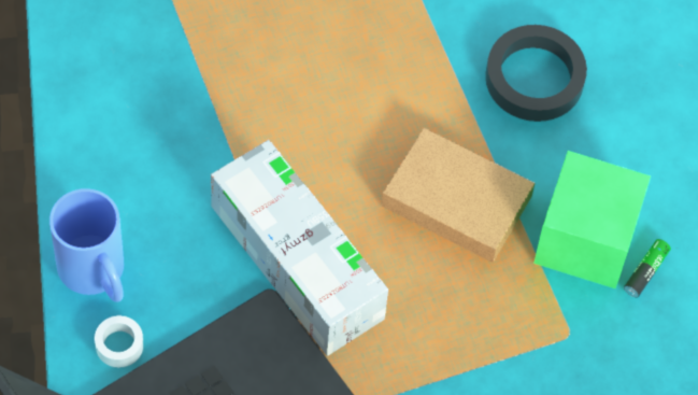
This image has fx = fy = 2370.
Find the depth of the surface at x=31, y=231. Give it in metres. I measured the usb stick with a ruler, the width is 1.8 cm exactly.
3.41

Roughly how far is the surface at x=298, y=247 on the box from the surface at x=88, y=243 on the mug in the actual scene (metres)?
0.23

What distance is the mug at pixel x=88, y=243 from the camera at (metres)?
2.41

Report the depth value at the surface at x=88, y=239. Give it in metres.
2.41

